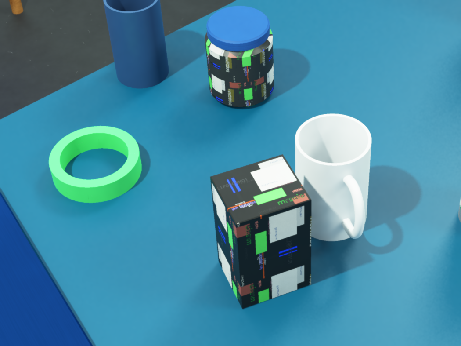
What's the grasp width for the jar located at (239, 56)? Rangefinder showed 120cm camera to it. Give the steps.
Distance = 120.0 cm, as given
Edge pixels: (207, 57), (273, 55)
Span in pixels = √((273 − 207)² + (57 − 55)²) = 66 px
Focal length ≈ 940 px
Actual span = distance × span in pixels ÷ focal length = 120.0 × 66 ÷ 940 = 8.4 cm
